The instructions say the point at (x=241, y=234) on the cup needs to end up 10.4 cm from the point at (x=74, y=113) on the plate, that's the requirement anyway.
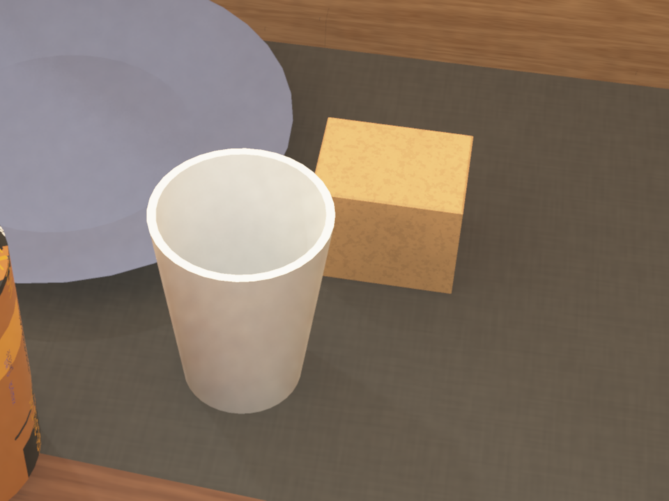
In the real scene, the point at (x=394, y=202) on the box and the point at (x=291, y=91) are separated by 13.9 cm, point to point.
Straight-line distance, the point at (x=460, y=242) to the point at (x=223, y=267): 11.6 cm.
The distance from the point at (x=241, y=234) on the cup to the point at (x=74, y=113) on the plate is 15.2 cm.
